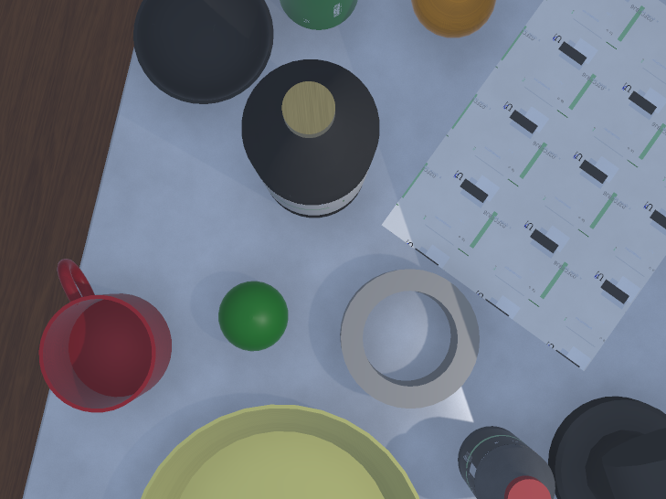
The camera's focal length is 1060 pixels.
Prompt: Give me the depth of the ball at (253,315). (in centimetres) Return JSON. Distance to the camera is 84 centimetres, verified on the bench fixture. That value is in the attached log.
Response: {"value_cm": 84}

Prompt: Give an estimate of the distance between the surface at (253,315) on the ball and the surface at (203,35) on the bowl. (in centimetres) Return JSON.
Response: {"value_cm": 24.6}

